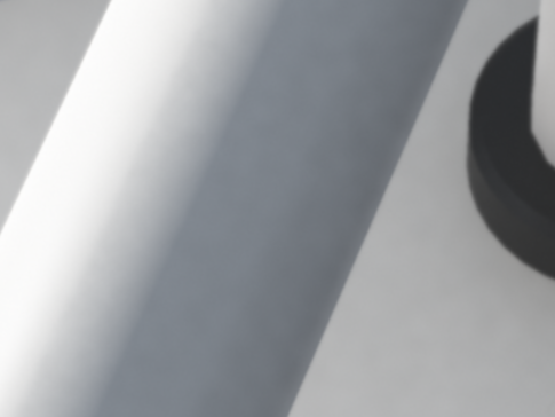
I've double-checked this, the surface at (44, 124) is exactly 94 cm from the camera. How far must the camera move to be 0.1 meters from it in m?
That would be 0.84 meters.
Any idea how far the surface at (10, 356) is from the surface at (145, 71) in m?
0.054 meters
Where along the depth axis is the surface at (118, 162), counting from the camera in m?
0.447 meters.
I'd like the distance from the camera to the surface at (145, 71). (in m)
That's 0.453 meters.
